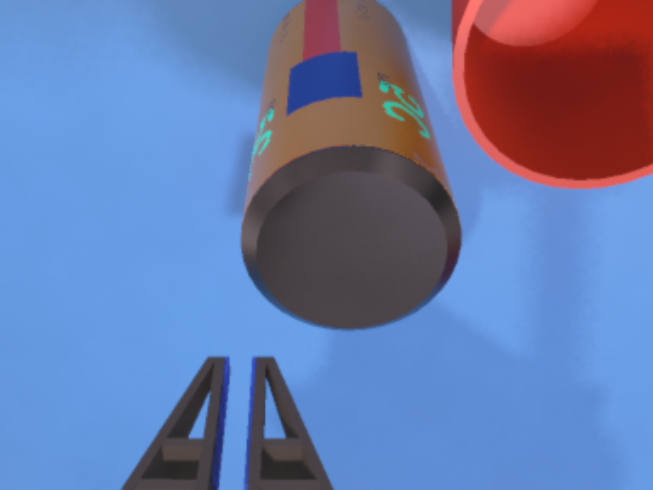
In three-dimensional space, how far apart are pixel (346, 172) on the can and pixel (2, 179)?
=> 20.9 cm
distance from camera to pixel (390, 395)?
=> 39.3 cm
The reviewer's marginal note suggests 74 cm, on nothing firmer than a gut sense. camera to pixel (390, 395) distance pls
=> 39.3 cm
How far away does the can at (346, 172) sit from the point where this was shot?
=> 17 cm
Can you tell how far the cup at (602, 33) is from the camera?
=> 27.1 cm
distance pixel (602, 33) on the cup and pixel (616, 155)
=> 6.1 cm
